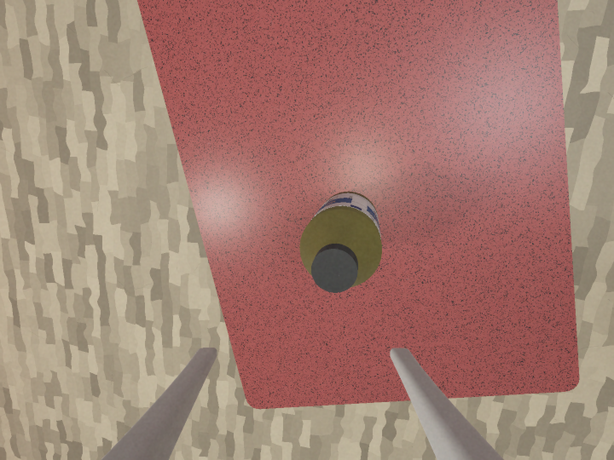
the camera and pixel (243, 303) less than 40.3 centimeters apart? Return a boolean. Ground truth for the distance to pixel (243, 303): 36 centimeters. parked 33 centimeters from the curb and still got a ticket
true
